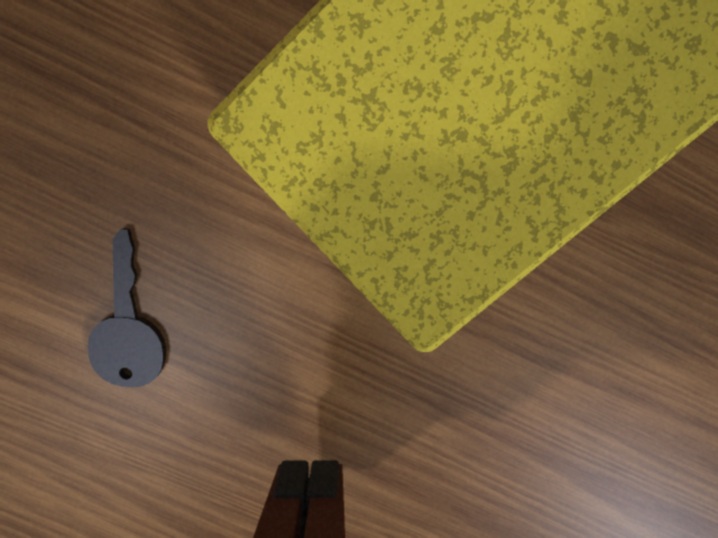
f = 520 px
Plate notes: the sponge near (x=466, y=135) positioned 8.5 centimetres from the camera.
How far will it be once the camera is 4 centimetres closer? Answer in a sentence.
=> Going by the figure you gave, it's 4.5 centimetres.
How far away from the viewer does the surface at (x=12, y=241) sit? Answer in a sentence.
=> The surface at (x=12, y=241) sits 11.9 centimetres from the camera.
